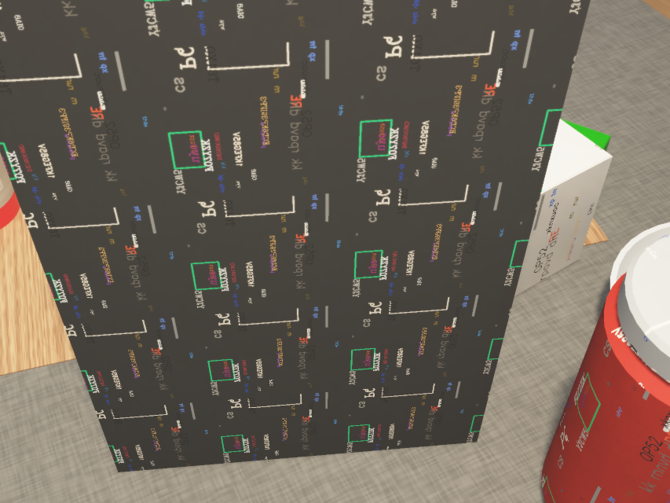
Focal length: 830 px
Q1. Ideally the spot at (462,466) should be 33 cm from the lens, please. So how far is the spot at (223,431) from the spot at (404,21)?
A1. Estimated: 22.8 cm.

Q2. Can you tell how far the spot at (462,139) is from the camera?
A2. Depth: 27.9 cm.

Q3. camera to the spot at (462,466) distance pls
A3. The camera is 42 cm from the spot at (462,466).

